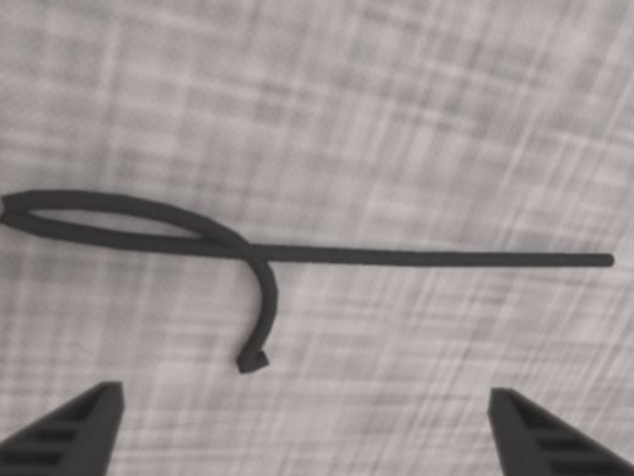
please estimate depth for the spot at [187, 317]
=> 174 millimetres
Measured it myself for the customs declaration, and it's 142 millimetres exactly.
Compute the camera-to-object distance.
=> 142 millimetres
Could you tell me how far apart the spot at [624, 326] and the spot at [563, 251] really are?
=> 40 millimetres
